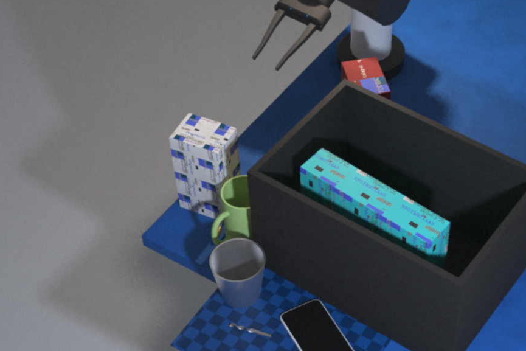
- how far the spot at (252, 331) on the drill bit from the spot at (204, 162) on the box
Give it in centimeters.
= 29
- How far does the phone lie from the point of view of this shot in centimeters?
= 166
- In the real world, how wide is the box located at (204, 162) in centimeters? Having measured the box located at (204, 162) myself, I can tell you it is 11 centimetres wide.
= 11
